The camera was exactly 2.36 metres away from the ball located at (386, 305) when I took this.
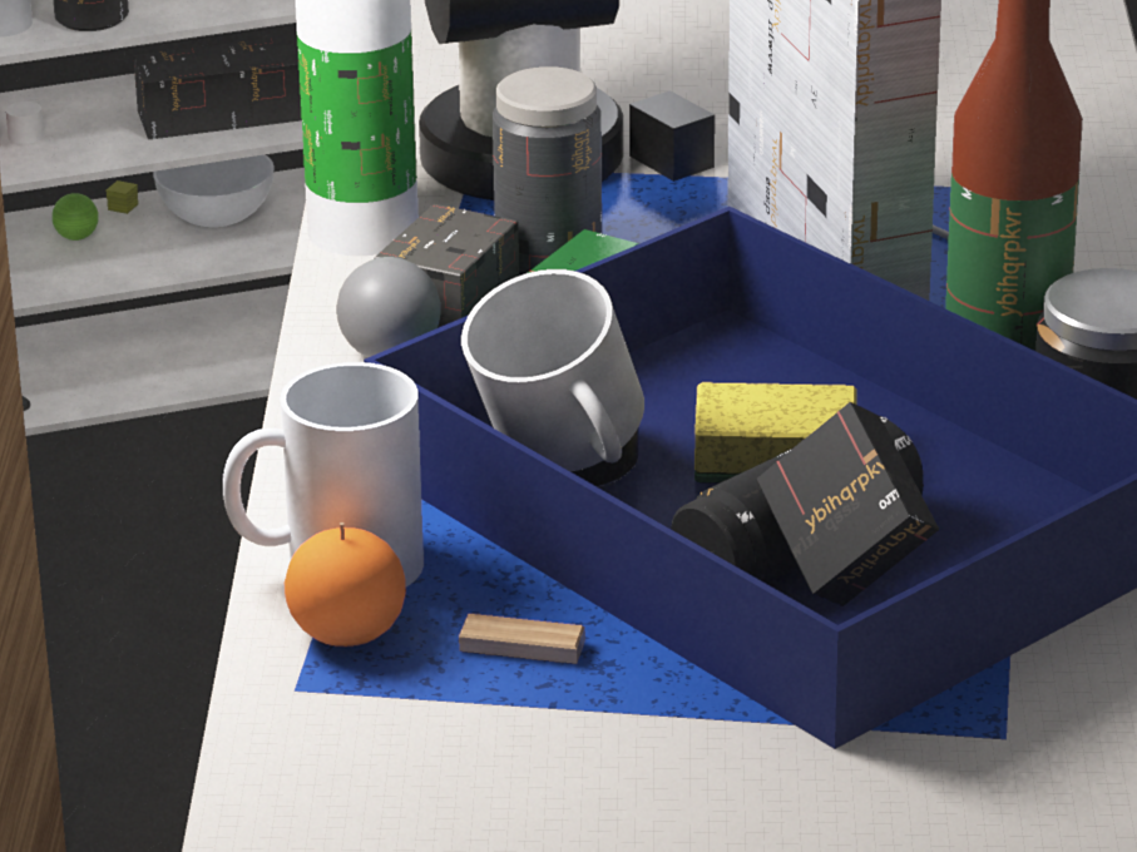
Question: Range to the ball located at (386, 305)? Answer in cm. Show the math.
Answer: Distance from the camera = 236.0 cm (as stated)
So the depth is 236.0 cm.
